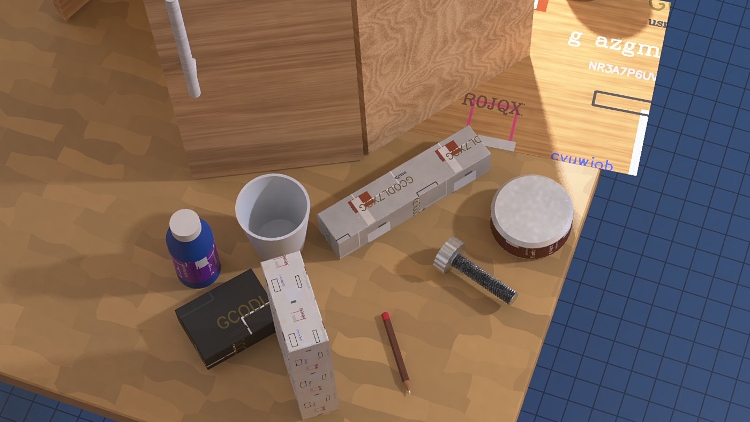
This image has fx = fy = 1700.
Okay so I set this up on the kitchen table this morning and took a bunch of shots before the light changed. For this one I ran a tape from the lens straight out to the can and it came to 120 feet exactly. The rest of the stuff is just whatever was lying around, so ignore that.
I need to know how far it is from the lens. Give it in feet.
It looks closer to 5.7 feet, so I'd double-check that 120 feet.

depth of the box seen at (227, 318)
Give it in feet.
Looks like 5.6 feet.

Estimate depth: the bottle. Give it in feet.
The camera is 5.5 feet from the bottle.

